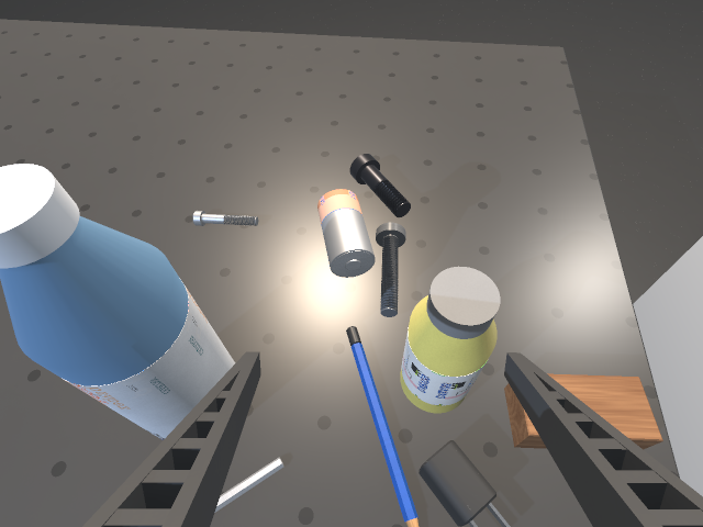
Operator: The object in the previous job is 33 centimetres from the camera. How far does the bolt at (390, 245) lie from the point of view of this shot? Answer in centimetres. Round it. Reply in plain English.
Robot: 30 centimetres.
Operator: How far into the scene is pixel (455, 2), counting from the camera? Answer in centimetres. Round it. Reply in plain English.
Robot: 227 centimetres from the camera.
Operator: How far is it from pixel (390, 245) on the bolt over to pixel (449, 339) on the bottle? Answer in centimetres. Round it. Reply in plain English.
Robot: It comes to 13 centimetres.
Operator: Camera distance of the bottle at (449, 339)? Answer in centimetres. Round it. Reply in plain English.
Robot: Roughly 18 centimetres from the viewpoint.
